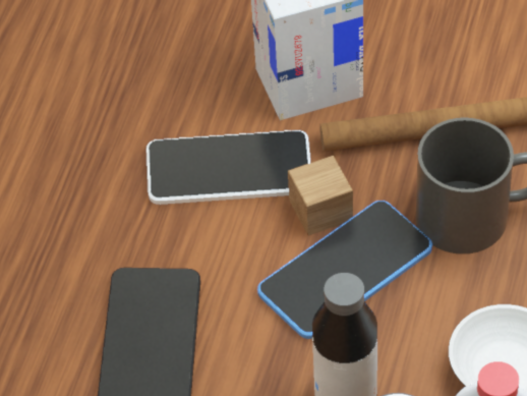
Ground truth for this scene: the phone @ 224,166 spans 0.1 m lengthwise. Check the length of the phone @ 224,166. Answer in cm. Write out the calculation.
Actual size ≈ 10.0 cm (from the question)
There's nothing to calculate: the length is 10.0 cm.
